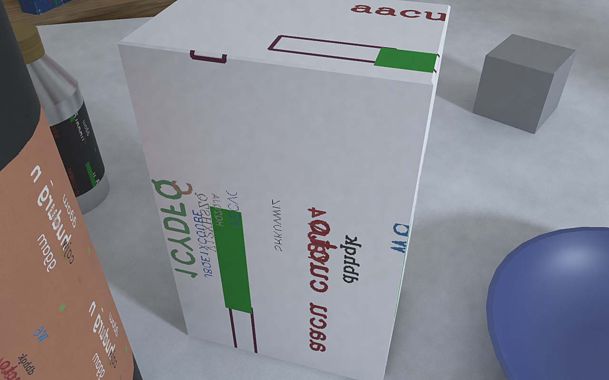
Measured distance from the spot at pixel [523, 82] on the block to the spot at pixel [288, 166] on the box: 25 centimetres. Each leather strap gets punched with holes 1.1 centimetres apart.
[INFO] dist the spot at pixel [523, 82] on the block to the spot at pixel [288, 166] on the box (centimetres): 25
